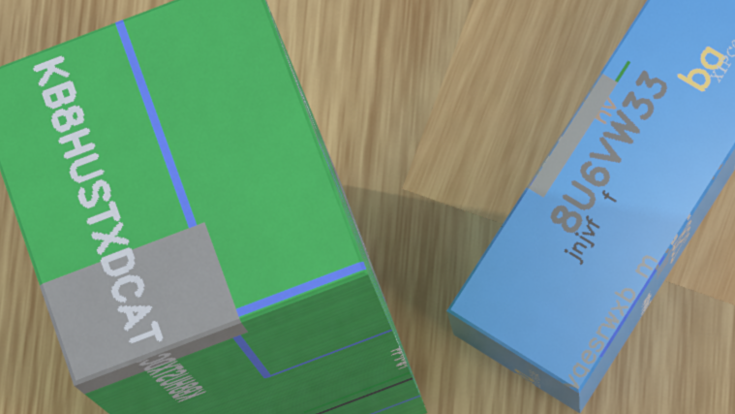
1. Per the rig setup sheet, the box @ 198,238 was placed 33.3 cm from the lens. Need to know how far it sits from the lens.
33.3 cm.
